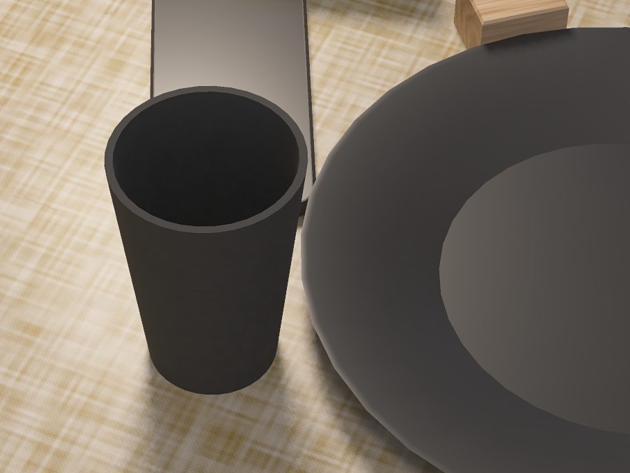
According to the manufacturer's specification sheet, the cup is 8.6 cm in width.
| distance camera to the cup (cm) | 96.6 |
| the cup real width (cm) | 8.6 |
